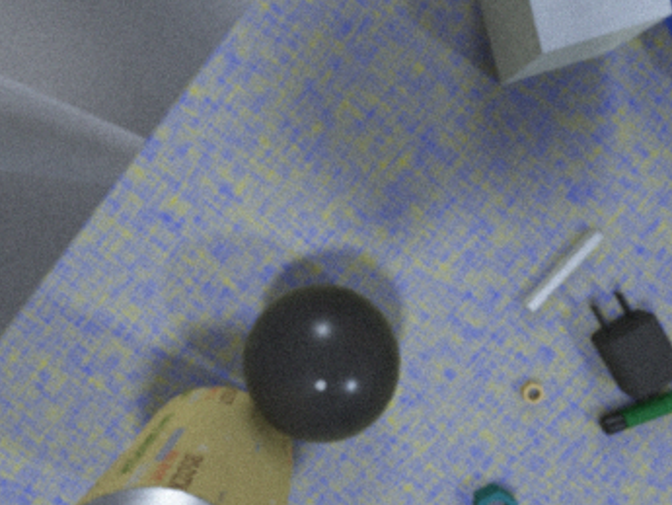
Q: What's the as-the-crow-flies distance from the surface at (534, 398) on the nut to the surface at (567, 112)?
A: 0.137 m
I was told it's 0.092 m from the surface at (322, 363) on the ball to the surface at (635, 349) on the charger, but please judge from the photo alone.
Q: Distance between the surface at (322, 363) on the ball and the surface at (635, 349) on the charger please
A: 0.148 m
